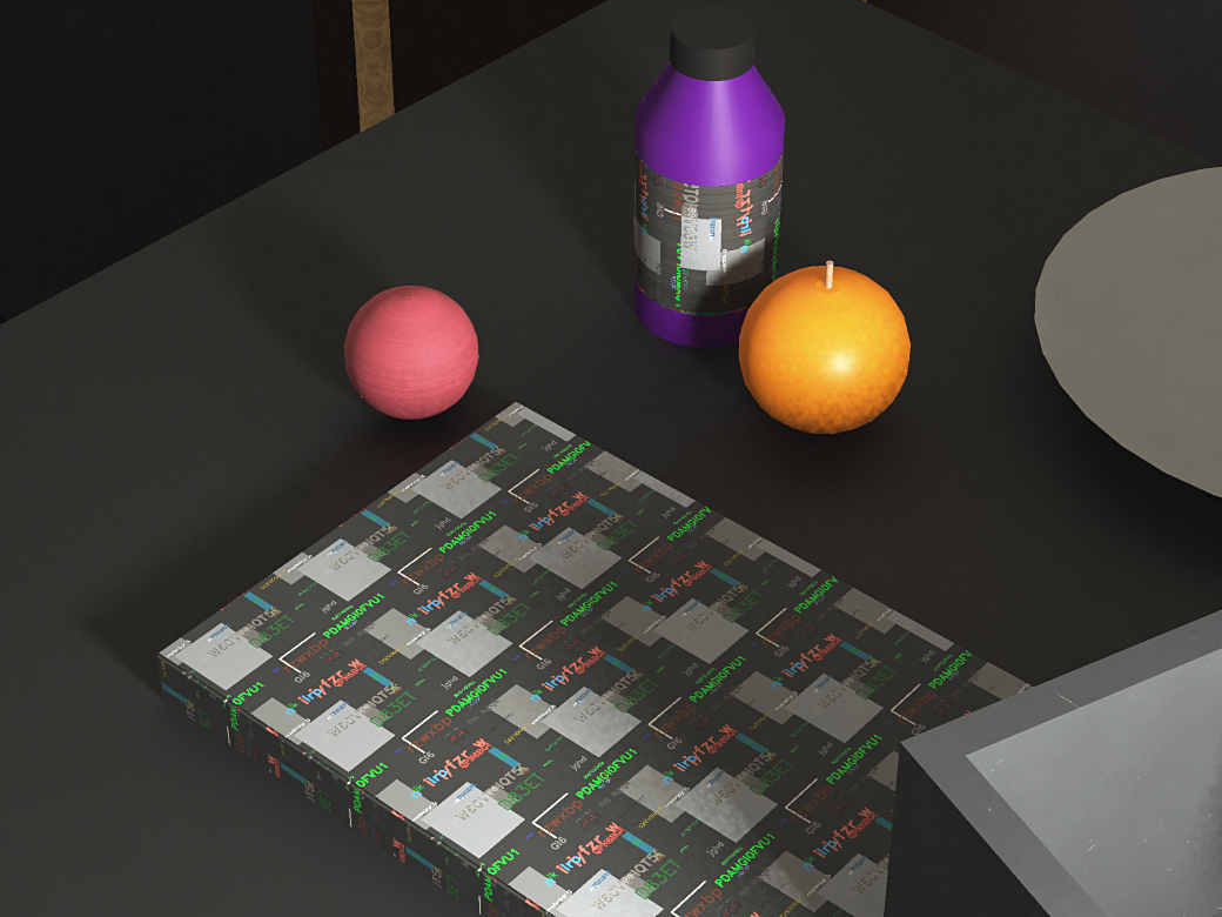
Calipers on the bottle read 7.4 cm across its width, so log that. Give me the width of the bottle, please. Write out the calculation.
Real span ≈ 7.4 cm (from the question)
So the width is 7.4 cm.
